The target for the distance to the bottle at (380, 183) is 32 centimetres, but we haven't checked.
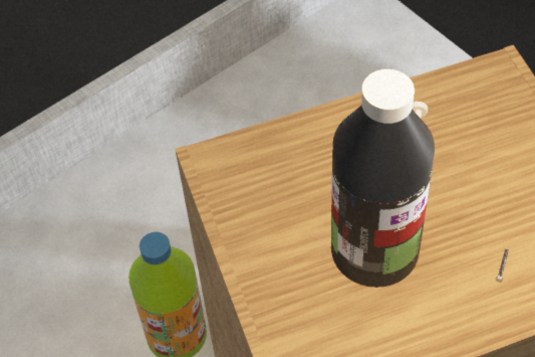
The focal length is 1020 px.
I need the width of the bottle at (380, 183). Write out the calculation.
Distance from the camera ≈ 63.6 cm
Edges: (333, 177), (430, 179)
Apparent size = √((430 − 333)² + (179 − 177)²) = 97 px
Actual size = distance from the camera × apparent size ÷ focal length = 63.6 × 97 ÷ 1020 = 6.0 cm
